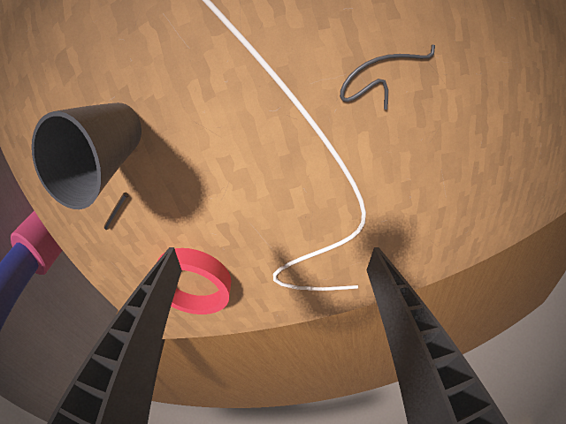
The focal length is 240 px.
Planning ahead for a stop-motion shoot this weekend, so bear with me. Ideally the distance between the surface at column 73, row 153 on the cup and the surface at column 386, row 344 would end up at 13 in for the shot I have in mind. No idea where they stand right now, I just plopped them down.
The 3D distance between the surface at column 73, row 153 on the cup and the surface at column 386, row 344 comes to 101.5 in.
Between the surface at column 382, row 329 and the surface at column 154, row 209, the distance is 82.1 in.
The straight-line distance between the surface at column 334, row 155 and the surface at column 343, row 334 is 75.6 in.
